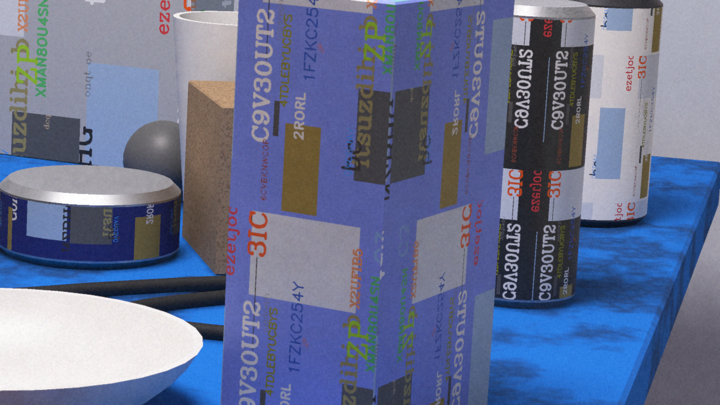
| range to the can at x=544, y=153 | 981 millimeters |
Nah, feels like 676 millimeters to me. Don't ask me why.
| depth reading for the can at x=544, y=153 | 981 millimeters |
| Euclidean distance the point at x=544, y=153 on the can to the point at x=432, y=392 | 217 millimeters |
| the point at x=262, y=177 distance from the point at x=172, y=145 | 428 millimeters |
